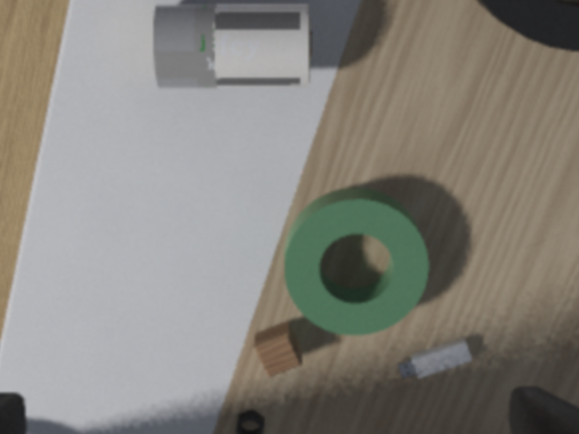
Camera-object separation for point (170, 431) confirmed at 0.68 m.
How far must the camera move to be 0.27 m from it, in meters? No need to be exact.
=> 0.41 m.
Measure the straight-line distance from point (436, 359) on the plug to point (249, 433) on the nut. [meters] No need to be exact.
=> 0.13 m.
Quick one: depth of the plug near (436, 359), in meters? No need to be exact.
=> 0.65 m.
